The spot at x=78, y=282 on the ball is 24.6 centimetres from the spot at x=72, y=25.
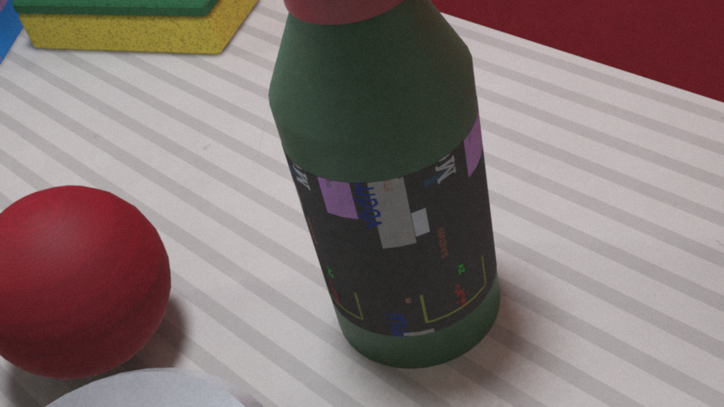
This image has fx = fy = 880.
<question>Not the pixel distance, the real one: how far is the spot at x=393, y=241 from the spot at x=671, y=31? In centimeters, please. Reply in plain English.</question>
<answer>38 centimetres</answer>
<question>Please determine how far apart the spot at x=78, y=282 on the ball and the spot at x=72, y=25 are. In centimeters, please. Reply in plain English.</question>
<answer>Using the given value, 24.6 centimetres.</answer>
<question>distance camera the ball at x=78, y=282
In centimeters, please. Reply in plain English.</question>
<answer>That's 27.8 centimetres.</answer>
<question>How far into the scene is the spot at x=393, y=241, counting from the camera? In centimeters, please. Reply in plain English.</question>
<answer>25.5 centimetres from the camera.</answer>
